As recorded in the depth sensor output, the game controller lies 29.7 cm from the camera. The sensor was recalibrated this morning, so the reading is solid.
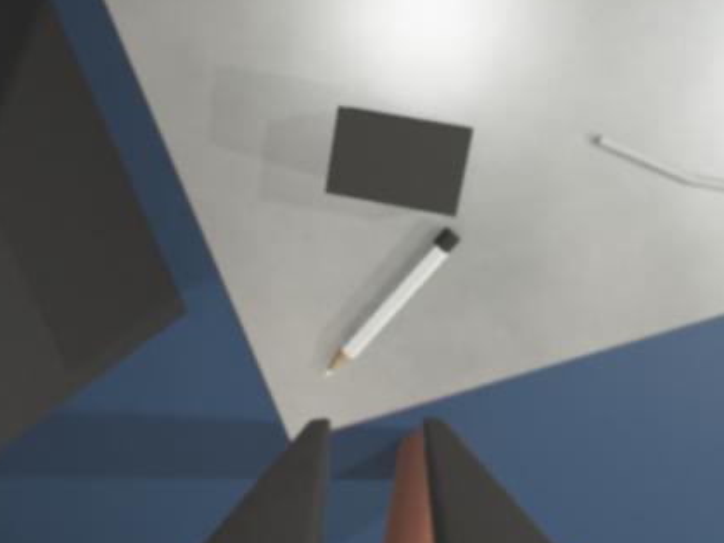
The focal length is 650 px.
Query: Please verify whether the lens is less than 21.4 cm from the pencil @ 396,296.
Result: no
